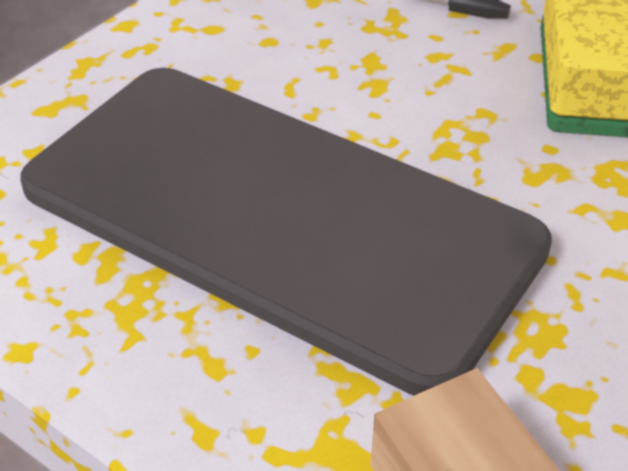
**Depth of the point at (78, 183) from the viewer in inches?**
12

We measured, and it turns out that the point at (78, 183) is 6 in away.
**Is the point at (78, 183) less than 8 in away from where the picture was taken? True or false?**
true

